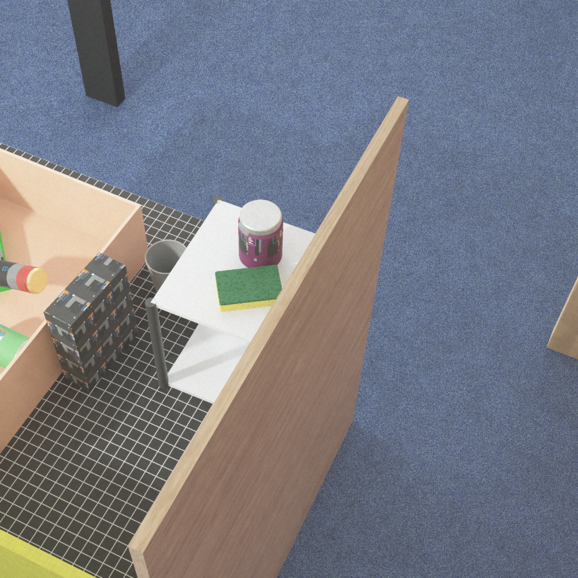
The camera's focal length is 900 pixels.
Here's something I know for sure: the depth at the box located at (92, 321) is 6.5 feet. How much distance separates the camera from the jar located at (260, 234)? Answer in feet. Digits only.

6

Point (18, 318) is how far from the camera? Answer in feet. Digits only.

7.3

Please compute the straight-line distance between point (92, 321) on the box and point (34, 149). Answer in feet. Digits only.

6.1

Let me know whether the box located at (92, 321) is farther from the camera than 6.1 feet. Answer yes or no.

Yes.

